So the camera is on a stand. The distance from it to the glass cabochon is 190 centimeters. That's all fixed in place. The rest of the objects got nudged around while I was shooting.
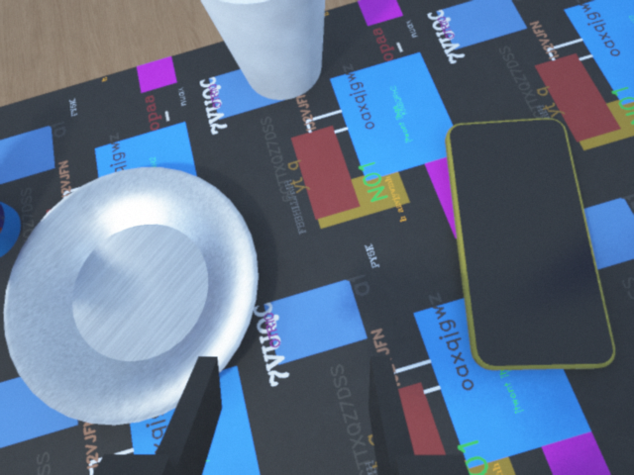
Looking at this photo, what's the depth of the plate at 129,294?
28.7 centimeters.
